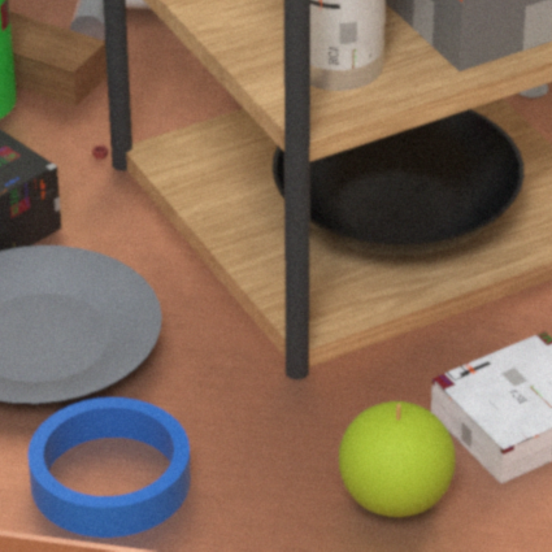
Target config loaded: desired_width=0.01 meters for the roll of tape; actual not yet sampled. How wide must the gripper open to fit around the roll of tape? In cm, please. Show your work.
Distance ≈ 152.3 cm
Opposite edges: (30, 472), (188, 462)
Size in the image = √((188 − 30)² + (472 − 462)²) = 158 px
Focal length ≈ 2630 px
True size = distance × size in the image ÷ focal length = 152.3 × 158 ÷ 2630 = 9.1 cm
